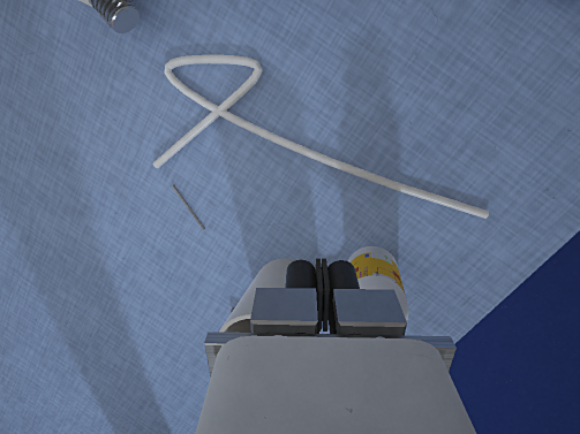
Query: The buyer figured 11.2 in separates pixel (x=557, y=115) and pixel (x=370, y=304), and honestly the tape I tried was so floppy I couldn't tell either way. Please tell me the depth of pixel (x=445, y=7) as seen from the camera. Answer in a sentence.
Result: Seen from the camera, pixel (x=445, y=7) lies at a depth of 9.2 in.
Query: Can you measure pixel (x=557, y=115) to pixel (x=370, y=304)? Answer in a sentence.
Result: Measured in 3D, the distance from pixel (x=557, y=115) to pixel (x=370, y=304) is 9 in.
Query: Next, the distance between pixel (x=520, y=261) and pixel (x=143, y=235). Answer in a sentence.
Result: Between pixel (x=520, y=261) and pixel (x=143, y=235), the distance is 13.8 in.
